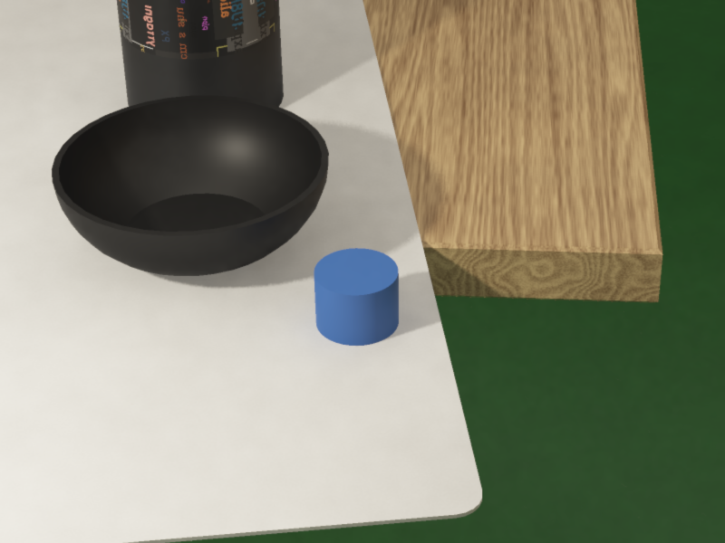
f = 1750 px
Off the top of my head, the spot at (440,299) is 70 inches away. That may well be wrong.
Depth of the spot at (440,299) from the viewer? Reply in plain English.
It's about 84.6 inches away.

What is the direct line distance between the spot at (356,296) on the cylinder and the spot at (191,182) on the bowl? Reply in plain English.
Around 5.4 inches.

